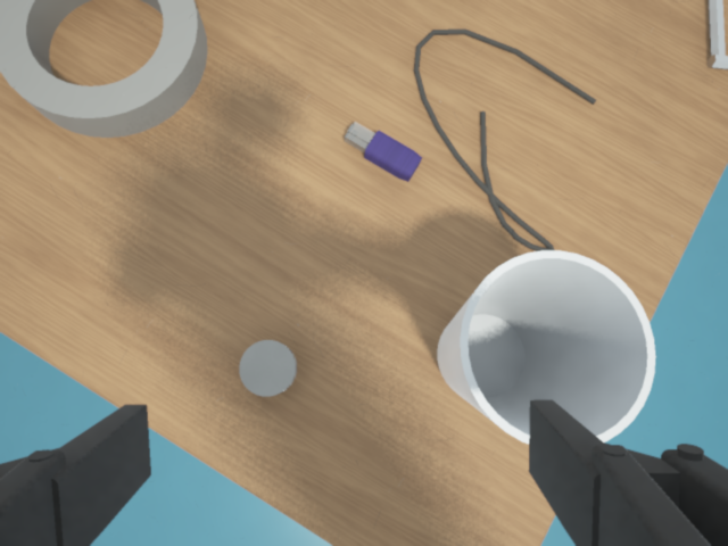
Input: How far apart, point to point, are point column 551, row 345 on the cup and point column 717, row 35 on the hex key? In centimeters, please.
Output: 24.2
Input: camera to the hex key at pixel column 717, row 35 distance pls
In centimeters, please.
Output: 33.5
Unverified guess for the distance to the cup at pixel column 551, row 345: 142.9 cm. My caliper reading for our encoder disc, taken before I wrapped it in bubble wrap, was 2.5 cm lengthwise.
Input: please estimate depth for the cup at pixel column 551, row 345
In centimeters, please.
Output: 26.5
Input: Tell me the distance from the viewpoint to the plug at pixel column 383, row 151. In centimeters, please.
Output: 30.2
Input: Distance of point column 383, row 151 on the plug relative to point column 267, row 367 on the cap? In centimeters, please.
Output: 13.9
